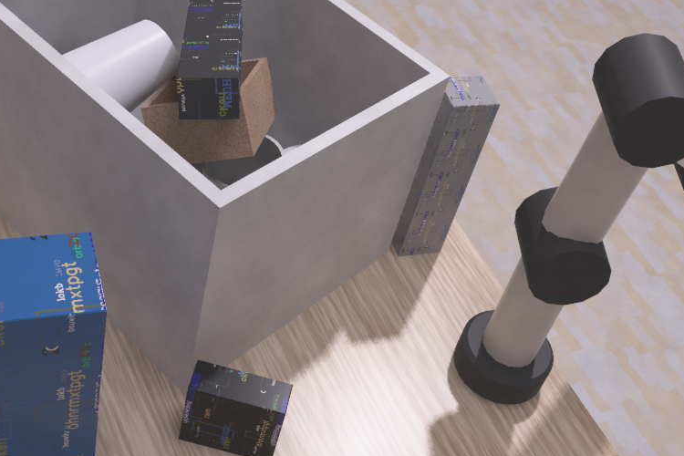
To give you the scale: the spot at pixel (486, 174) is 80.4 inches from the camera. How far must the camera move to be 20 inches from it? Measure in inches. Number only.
60.4
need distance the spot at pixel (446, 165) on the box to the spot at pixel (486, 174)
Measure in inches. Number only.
49.7
